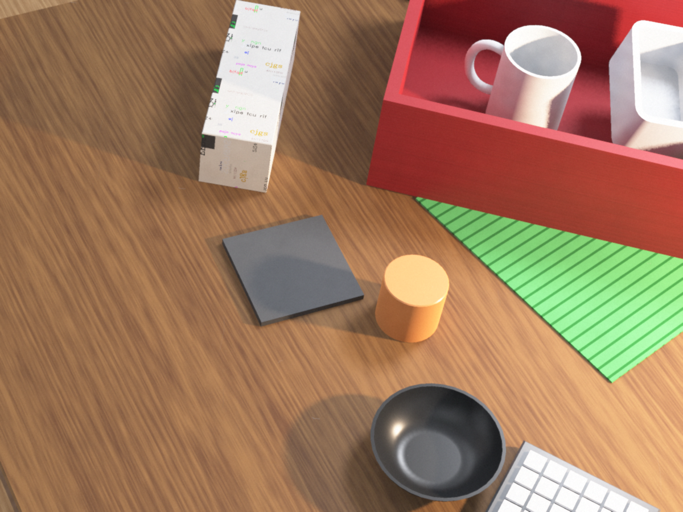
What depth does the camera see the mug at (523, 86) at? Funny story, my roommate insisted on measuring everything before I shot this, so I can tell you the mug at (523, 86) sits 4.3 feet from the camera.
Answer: 4.3 feet.
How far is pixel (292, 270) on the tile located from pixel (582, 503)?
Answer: ~1 foot.
